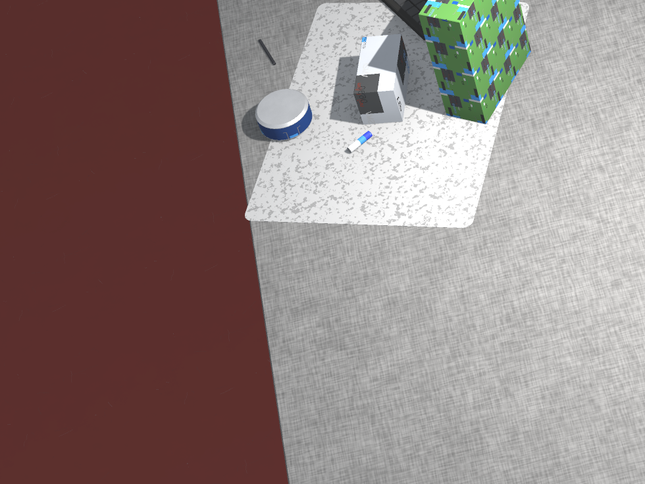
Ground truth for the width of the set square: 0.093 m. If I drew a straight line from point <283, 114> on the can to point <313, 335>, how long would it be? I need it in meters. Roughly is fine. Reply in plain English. The segment joining point <283, 114> on the can and point <313, 335> has a length of 0.4 m.
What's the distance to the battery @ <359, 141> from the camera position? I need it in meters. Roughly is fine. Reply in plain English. The distance between the lens and the battery @ <359, 141> is 3.1 m.
